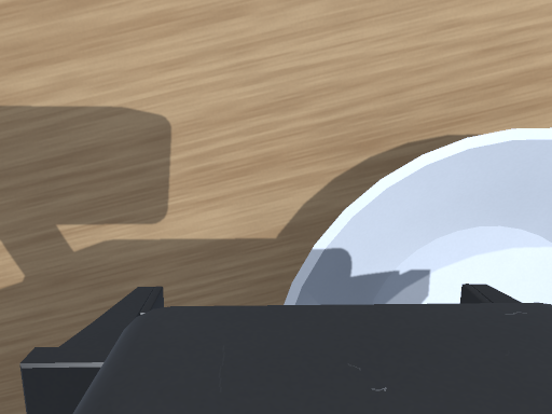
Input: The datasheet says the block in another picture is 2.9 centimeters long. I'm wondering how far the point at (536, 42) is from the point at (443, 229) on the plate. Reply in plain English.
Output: The distance is about 6.2 centimeters.
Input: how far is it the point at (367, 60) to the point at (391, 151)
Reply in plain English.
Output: That's roughly 2.8 centimeters.
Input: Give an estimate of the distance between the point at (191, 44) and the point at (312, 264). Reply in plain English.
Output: Approximately 7.2 centimeters.
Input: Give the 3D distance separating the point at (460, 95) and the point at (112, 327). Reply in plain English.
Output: Estimated: 11.7 centimeters.
